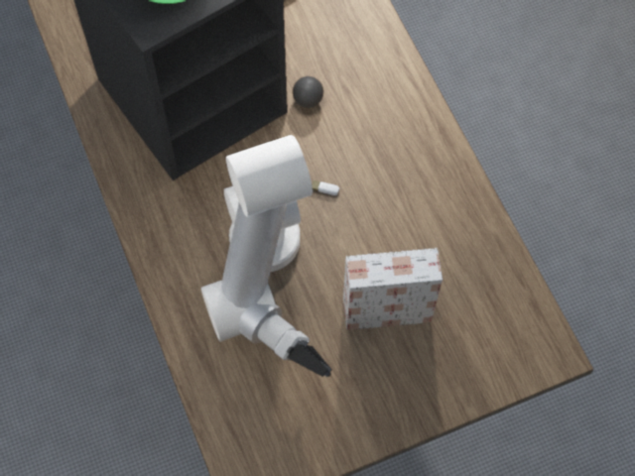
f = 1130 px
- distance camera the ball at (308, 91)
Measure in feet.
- Estimated at 7.7 ft.
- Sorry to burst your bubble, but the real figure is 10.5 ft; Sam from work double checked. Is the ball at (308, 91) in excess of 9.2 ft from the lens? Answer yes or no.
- yes
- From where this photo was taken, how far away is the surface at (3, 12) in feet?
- Depth: 15.7 ft.
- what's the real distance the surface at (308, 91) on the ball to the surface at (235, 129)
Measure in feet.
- I get 0.8 ft.
